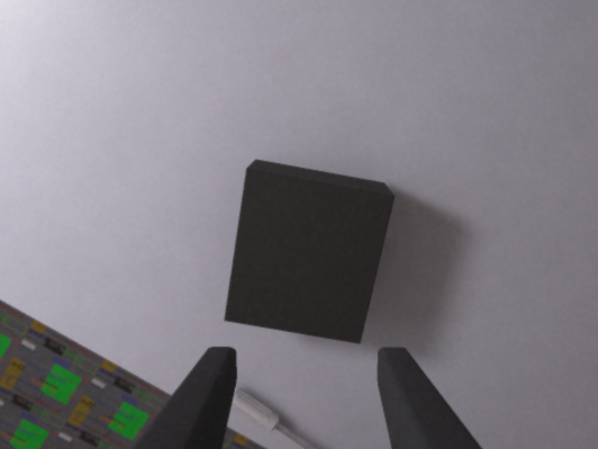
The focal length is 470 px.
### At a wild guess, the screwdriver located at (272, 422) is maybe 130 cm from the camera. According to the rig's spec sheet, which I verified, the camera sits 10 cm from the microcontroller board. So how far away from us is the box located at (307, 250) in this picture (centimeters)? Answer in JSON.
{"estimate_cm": 29.5}

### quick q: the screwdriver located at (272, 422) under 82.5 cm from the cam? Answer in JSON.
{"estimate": true}

